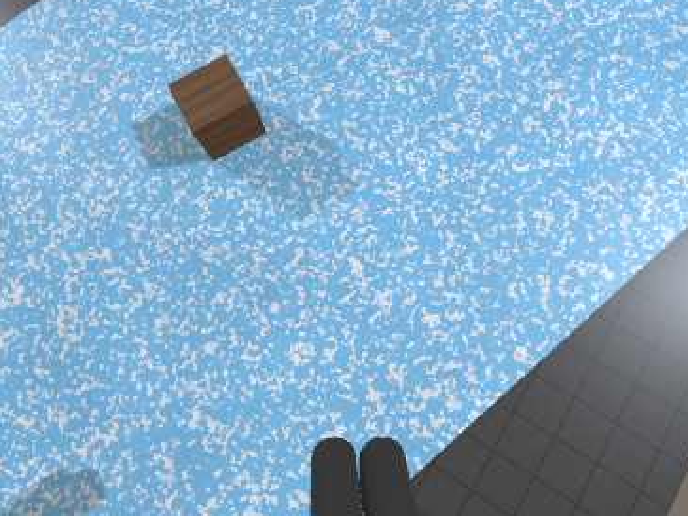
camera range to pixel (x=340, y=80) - 32.1 cm
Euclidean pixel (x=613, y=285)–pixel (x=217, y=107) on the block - 25.6 cm
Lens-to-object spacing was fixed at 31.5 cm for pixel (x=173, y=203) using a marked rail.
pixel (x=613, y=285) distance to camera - 28.8 cm
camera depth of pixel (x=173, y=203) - 31.5 cm
